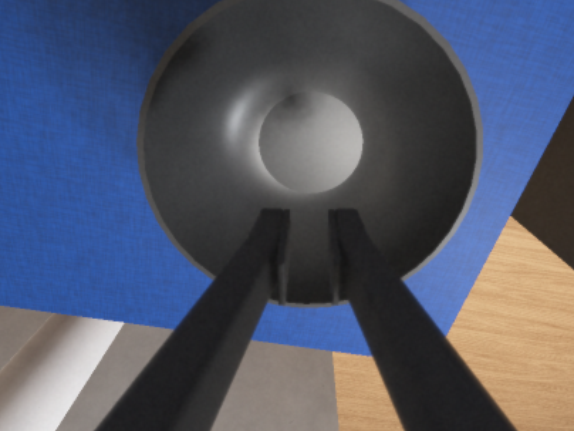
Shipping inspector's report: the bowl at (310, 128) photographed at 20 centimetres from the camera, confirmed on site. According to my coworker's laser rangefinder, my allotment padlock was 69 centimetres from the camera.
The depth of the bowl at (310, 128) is 20 centimetres.
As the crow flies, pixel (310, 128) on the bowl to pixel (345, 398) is 140 centimetres.
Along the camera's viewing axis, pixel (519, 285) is 105 centimetres out.
